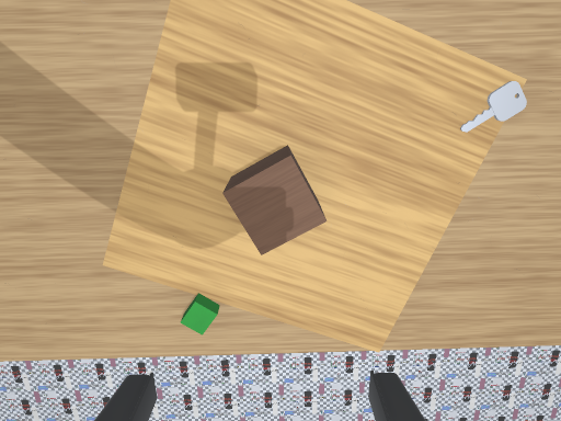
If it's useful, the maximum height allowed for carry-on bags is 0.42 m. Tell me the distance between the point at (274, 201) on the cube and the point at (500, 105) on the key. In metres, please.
approximately 0.212 m
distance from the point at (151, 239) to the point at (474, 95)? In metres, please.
approximately 0.316 m
